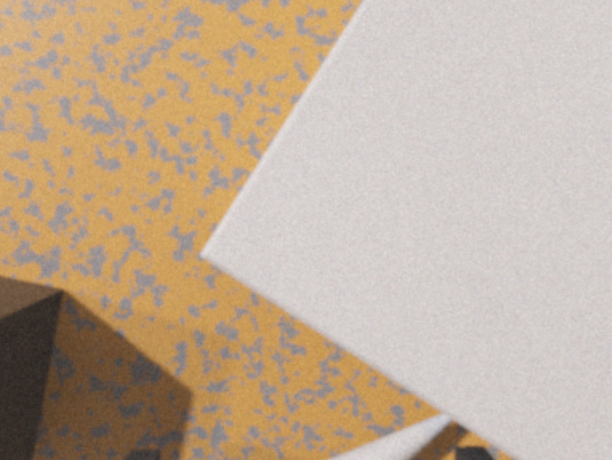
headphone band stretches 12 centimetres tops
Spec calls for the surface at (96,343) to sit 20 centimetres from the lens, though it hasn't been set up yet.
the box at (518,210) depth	11 centimetres.
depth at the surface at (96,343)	16 centimetres.
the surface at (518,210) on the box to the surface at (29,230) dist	11 centimetres.
